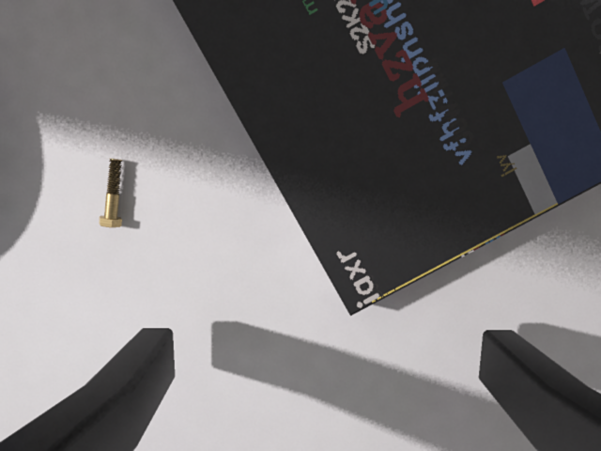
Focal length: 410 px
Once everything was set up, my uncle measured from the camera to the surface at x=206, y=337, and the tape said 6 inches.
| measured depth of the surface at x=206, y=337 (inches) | 6 |
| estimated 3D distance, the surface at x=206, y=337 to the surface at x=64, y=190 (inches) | 3 |
